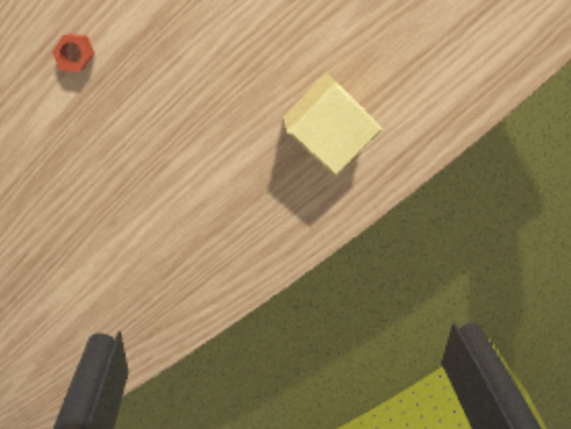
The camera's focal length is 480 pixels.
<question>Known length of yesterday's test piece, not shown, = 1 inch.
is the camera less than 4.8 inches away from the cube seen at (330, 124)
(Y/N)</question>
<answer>N</answer>
